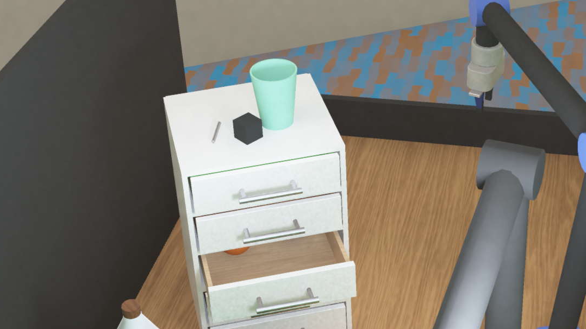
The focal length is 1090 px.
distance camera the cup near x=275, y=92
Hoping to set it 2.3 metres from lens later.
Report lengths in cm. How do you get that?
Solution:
Real size ≈ 6.9 cm
Endpoints: (255, 94), (294, 94)
Size in the image = 294 - 255 = 39 px
Distance = focal length × real size / size in the image = 1090 × 6.9 / 39 = 192.8 cm
